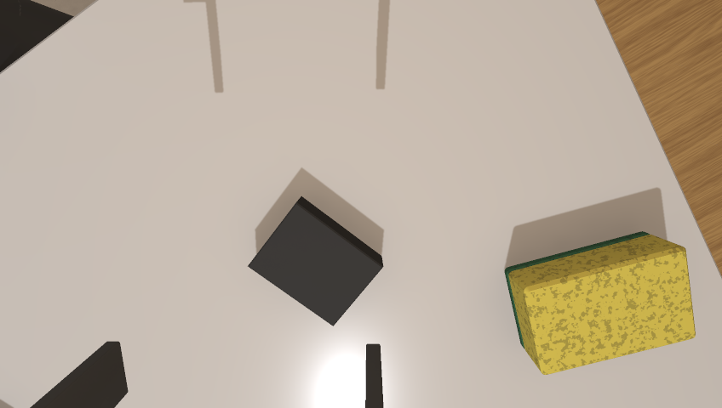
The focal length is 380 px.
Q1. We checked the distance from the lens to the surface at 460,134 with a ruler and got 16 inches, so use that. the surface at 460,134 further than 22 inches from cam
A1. no

